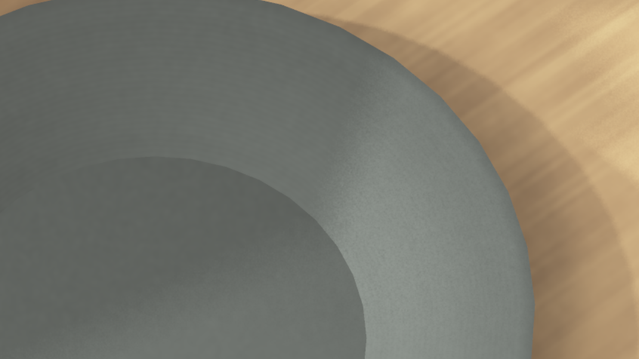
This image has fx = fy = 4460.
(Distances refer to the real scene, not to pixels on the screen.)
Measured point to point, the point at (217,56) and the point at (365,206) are 0.052 metres apart.
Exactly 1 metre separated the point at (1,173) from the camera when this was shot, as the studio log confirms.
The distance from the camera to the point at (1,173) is 1 metre.
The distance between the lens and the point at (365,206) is 0.994 metres.
